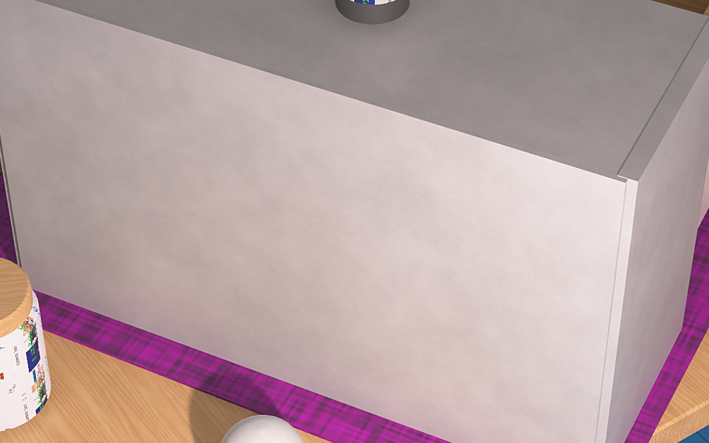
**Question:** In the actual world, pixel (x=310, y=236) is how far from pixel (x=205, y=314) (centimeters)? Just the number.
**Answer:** 13.4

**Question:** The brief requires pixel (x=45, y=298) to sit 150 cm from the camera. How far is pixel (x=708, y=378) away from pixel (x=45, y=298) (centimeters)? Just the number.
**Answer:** 46.6

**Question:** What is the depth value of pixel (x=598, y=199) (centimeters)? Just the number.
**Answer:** 111.9

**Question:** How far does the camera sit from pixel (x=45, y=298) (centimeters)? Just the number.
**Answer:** 141.4

